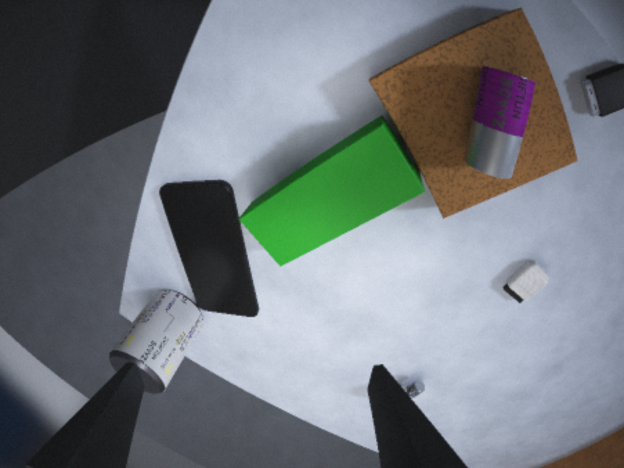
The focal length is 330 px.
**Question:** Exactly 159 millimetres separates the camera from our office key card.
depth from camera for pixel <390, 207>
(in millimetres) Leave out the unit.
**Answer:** 219

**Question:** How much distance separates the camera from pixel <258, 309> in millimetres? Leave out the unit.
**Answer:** 341

